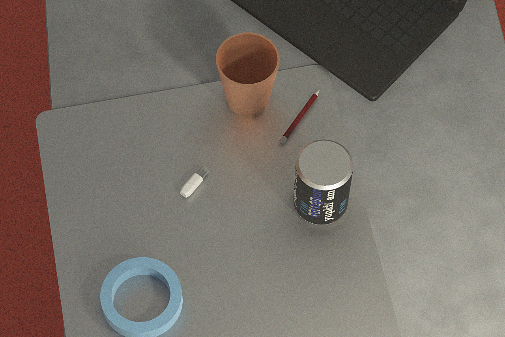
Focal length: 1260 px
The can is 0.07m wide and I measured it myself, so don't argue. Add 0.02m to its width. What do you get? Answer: 0.09m
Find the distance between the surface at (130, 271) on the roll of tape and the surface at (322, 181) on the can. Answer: 0.27m
